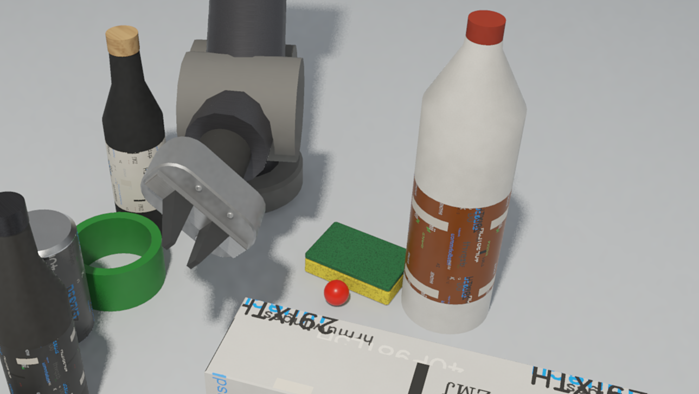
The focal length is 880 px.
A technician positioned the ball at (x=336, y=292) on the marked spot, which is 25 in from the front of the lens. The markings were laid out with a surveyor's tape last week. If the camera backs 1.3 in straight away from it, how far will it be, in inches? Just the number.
26.3
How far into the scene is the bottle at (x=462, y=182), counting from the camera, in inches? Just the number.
21.5
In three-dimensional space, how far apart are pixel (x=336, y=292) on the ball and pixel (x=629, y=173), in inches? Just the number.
12.6
